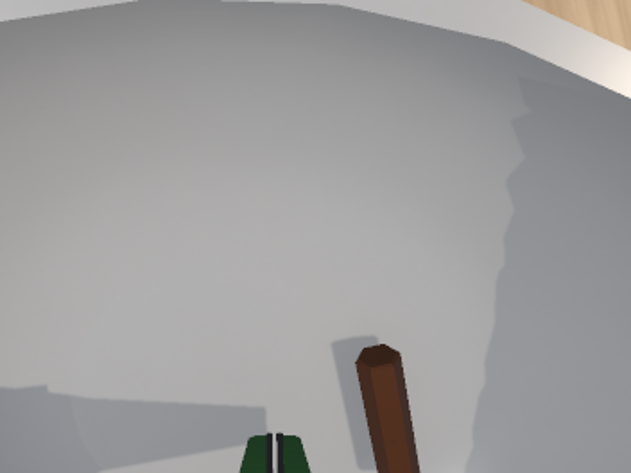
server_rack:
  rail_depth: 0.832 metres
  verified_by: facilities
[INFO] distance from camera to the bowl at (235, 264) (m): 0.107
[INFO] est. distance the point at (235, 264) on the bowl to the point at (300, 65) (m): 0.046
